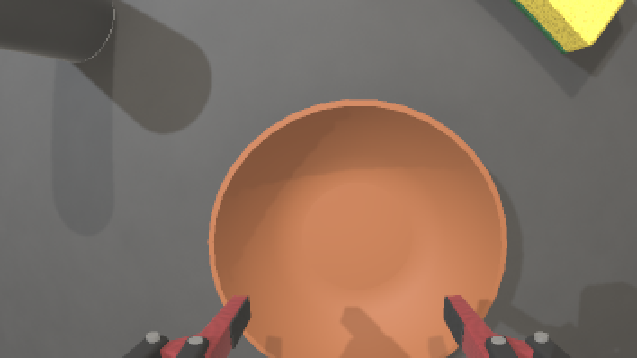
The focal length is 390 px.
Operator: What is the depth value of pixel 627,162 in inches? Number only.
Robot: 8.1
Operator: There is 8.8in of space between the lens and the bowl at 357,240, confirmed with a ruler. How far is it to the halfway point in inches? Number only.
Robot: 4.4
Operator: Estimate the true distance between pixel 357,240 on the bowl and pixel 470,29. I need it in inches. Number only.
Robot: 5.6
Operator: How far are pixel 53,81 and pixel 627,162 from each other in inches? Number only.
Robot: 15.8
